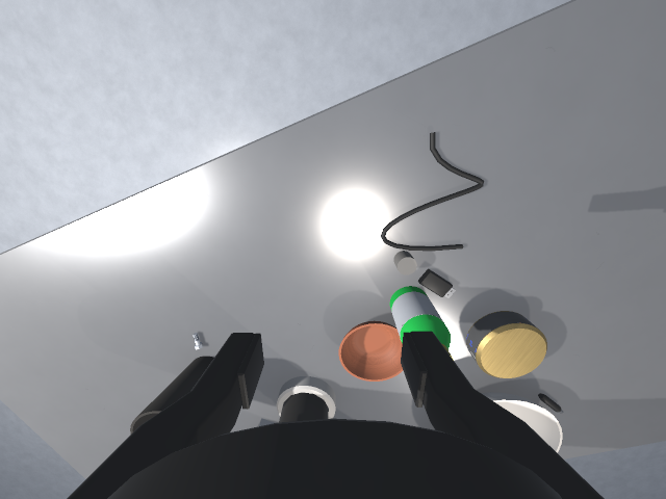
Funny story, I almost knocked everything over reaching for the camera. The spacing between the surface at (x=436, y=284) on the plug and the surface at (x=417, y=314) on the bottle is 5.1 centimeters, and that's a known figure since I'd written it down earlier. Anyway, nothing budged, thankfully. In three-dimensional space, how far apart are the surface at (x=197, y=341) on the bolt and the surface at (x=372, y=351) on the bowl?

20.1 centimeters

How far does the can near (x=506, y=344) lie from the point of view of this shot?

24.4 centimeters

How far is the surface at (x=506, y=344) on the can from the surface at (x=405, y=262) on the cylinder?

13.2 centimeters

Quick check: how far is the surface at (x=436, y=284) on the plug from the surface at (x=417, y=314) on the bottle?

5.1 centimeters

